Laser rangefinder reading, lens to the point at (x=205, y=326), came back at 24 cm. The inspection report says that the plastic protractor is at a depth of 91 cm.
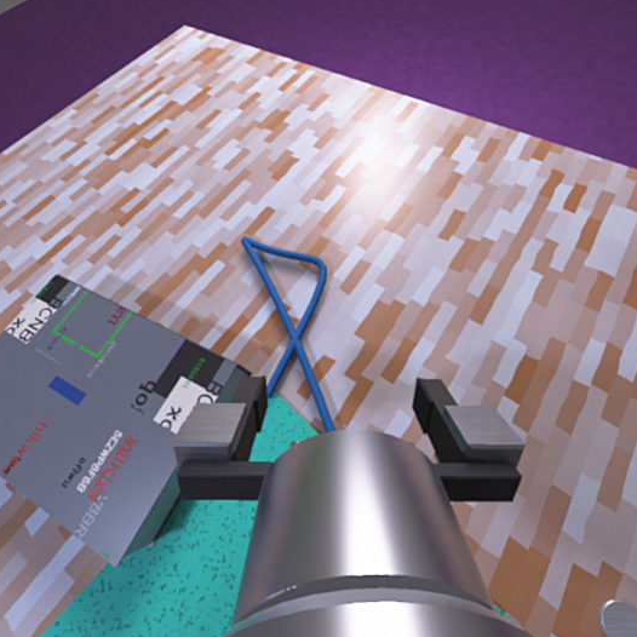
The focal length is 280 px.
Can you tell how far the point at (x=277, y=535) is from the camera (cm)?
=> The depth is 6 cm.
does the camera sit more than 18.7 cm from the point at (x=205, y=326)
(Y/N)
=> Y
